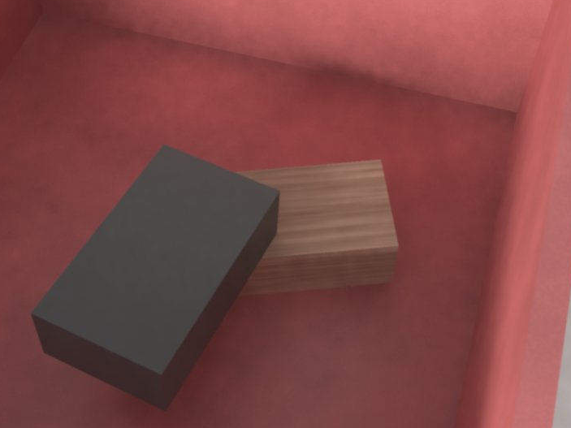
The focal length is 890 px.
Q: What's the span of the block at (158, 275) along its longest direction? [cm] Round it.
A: The longest visible dimension of the block at (158, 275) is 10 cm.
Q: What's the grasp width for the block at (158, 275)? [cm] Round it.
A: Edge to edge, the block at (158, 275) spans 6 cm.
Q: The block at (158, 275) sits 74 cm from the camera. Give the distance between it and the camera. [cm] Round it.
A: The depth of the block at (158, 275) is 74 cm.
